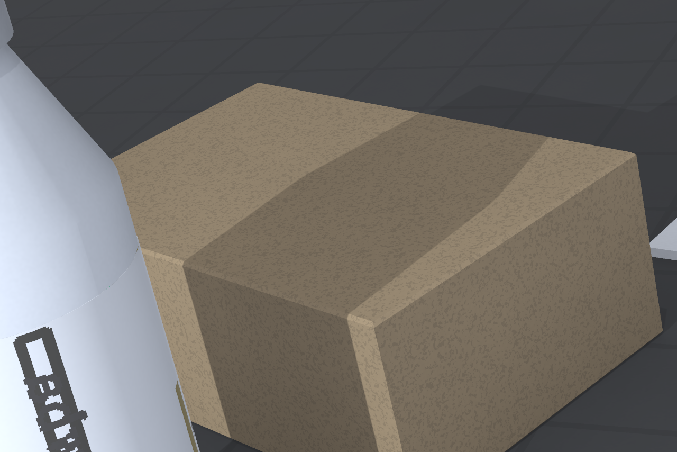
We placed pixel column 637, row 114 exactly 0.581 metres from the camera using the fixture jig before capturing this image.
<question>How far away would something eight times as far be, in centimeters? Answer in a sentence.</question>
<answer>That would be 464.8 centimeters.</answer>
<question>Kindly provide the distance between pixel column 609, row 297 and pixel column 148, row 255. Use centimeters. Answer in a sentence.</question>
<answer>It comes to 11.6 centimeters.</answer>
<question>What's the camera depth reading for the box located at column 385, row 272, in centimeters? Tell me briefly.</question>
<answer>39.7 centimeters.</answer>
